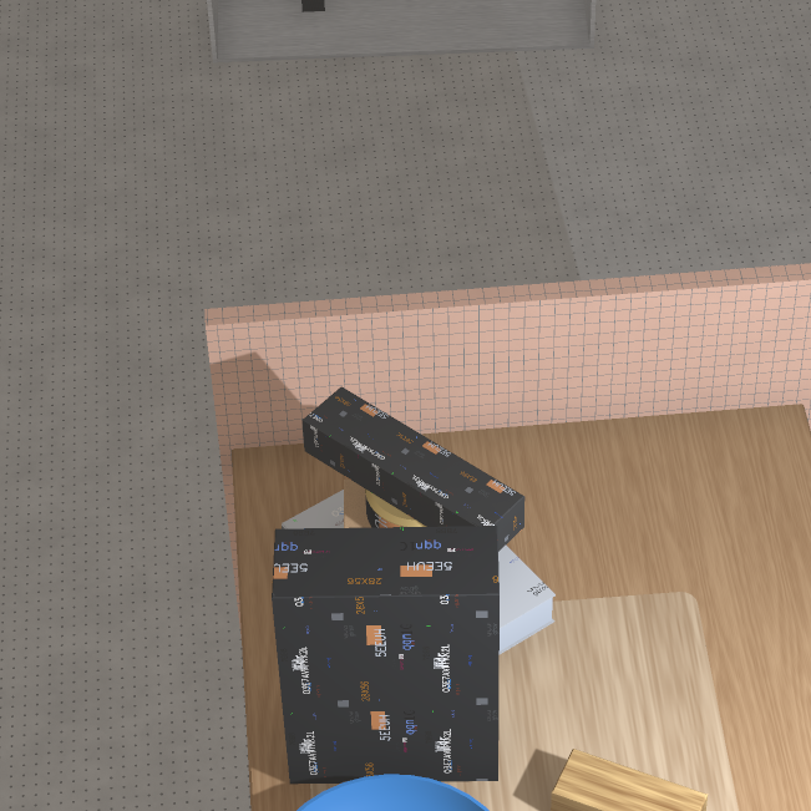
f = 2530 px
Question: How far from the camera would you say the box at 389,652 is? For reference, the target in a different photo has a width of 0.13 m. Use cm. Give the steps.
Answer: Real size ≈ 16.1 cm
Endpoints: (277, 656), (499, 653)
Size in pixels = sqrt((499 - 277)^2 + (656 - 653)^2) = 222 px
Distance = focal length * real size / size in pixels = 2530 * 16.1 / 222 = 183.5 cm
